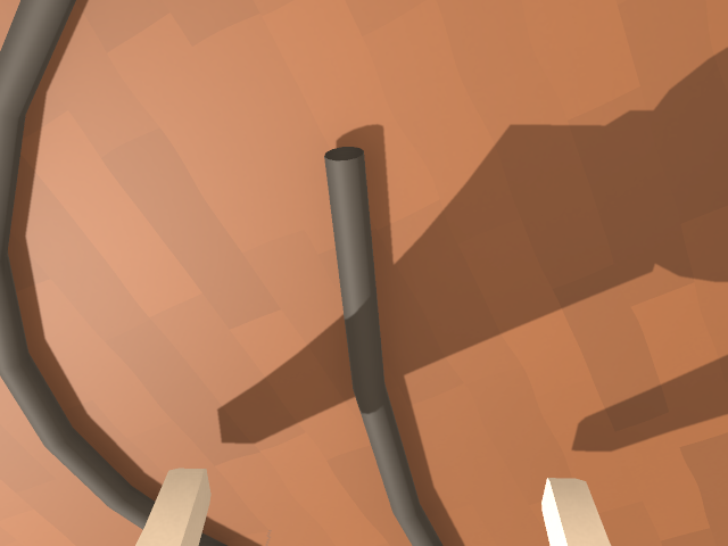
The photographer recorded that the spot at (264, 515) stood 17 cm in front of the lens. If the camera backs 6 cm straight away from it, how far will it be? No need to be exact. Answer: 23 cm.
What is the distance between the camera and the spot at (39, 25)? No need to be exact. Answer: 10 cm.
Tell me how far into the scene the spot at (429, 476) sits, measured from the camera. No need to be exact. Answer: 16 cm.
